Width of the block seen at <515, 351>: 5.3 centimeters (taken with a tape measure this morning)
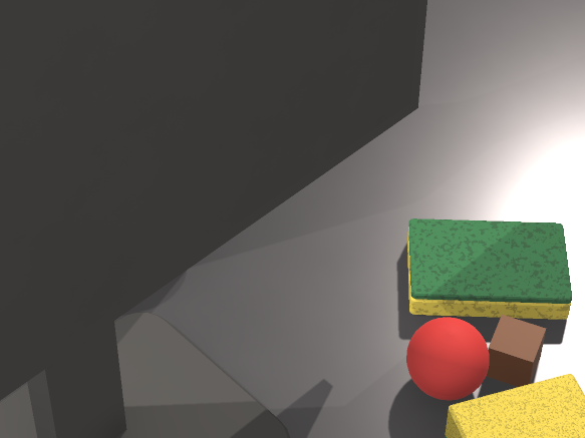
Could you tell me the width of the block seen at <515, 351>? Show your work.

Real size = 5.3 cm (as stated)
No estimate is needed, so the answer is 5.3 cm.
